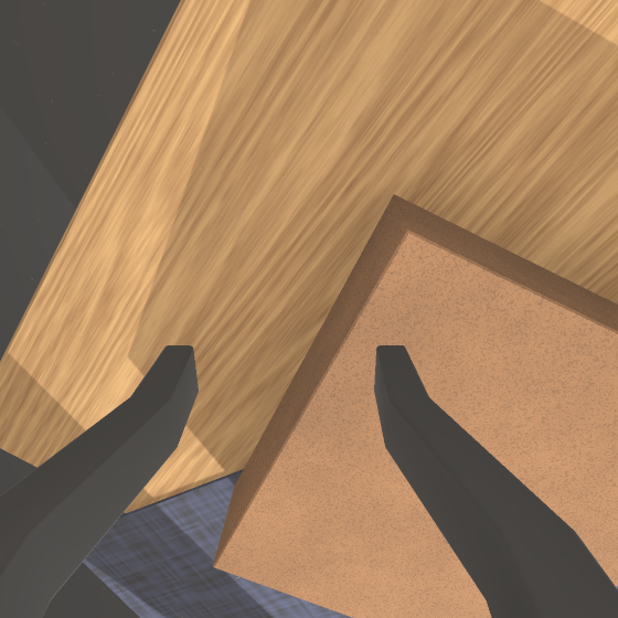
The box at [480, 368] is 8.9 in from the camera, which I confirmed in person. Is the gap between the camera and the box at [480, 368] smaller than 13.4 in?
Yes.
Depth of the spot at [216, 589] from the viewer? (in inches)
16.3 in.
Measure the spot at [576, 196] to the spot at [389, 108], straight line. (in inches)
4.3 in.
